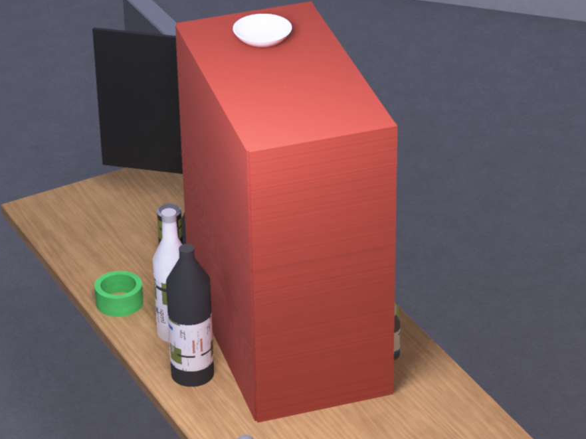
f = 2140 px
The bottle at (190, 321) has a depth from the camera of 13.9 ft.
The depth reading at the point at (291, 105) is 13.2 ft.
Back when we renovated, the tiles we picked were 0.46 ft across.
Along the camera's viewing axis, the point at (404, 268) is 20.2 ft out.
